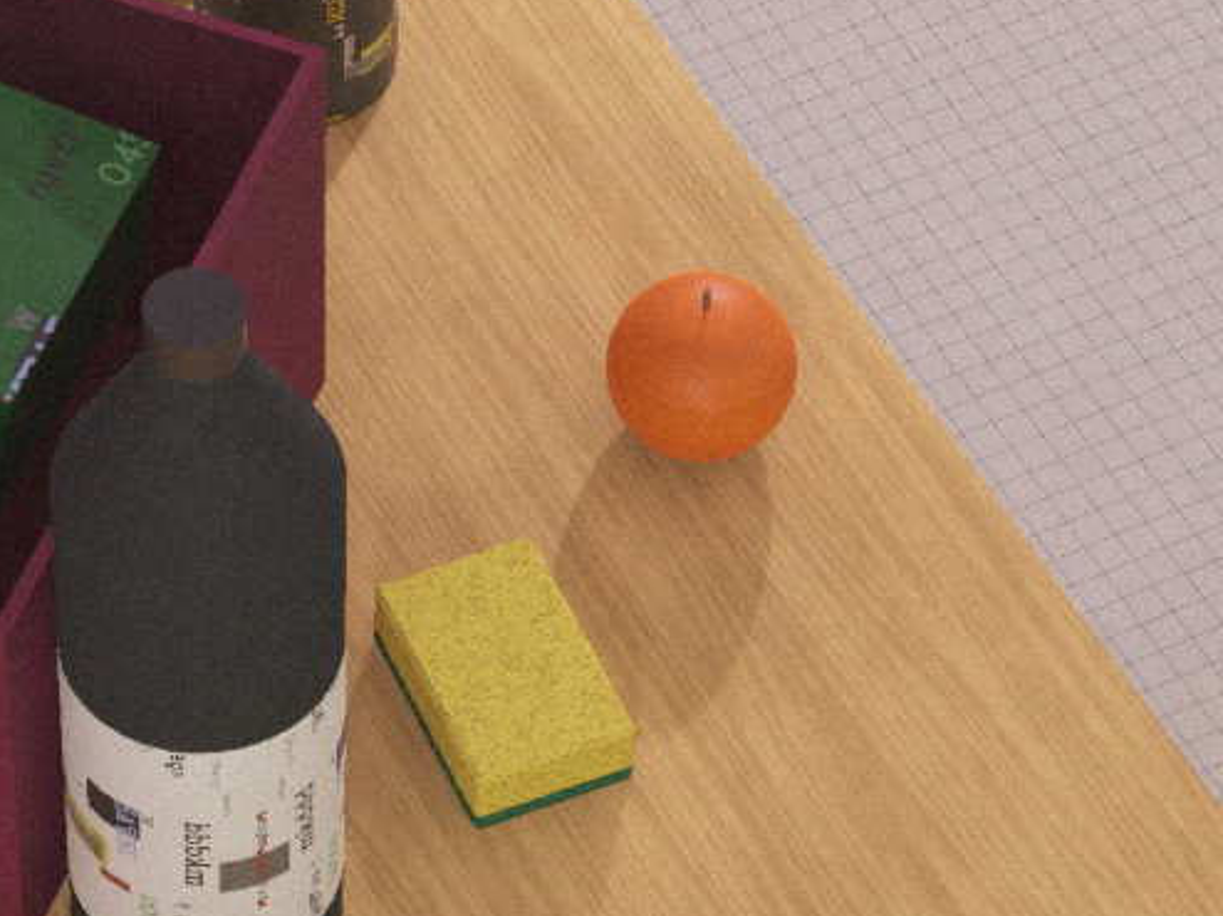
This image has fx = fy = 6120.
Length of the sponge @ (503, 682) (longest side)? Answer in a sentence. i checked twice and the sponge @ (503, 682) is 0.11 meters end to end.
The overall length of the sponge @ (503, 682) works out to 0.11 meters.
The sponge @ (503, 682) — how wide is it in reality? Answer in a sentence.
The physical width of the sponge @ (503, 682) comes out to 0.07 meters.
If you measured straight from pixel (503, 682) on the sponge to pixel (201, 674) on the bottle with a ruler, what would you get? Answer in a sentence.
The vector from pixel (503, 682) on the sponge to pixel (201, 674) on the bottle has a length of 0.27 meters.
